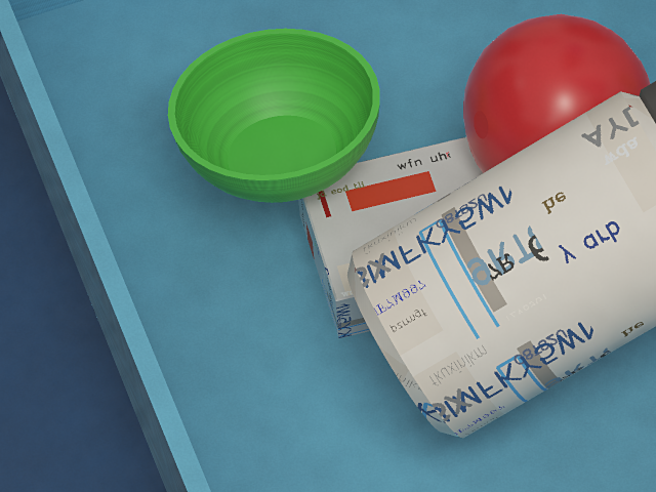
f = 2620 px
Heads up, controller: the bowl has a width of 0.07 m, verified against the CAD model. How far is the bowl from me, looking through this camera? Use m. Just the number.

0.898

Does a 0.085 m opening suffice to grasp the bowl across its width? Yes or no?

yes

